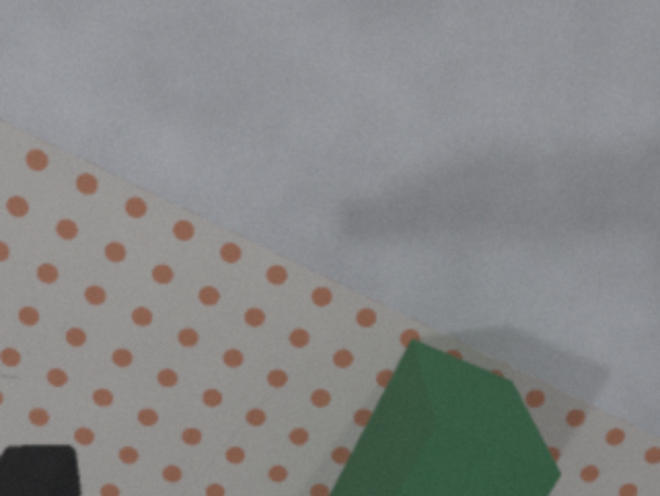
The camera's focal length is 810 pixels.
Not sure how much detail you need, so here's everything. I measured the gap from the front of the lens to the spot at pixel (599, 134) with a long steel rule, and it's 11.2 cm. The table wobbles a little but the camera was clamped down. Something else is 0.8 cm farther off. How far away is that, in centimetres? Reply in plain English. It works out to 12 cm.
